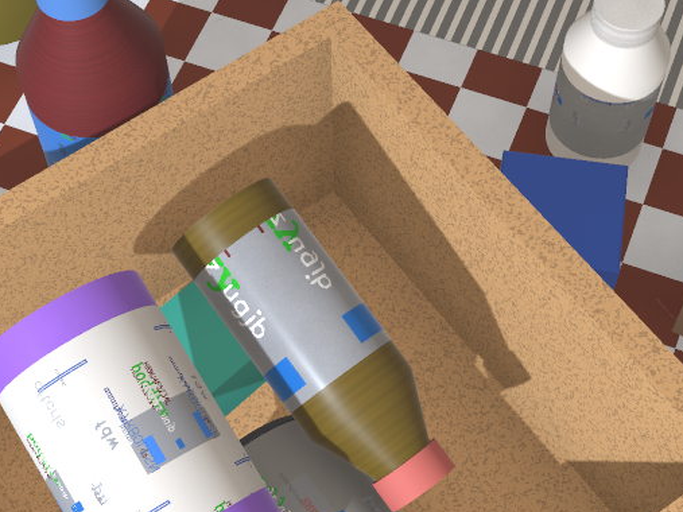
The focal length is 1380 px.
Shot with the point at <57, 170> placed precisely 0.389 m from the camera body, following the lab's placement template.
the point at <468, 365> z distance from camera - 0.45 m
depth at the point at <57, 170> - 0.389 m
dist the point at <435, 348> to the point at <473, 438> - 0.034 m
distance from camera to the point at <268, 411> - 0.442 m
